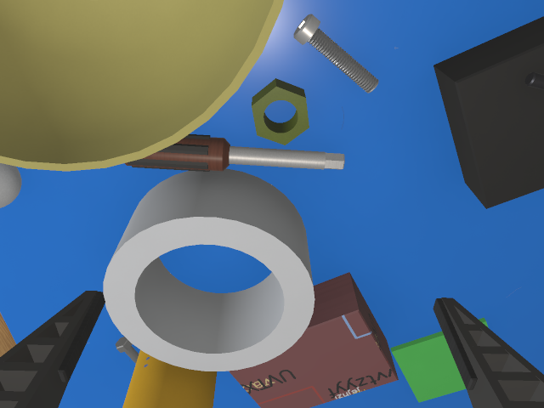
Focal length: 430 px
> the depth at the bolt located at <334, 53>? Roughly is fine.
about 0.19 m
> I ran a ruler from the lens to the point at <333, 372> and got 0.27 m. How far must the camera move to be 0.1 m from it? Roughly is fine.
0.17 m
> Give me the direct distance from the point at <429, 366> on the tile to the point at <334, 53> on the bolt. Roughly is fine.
about 0.24 m
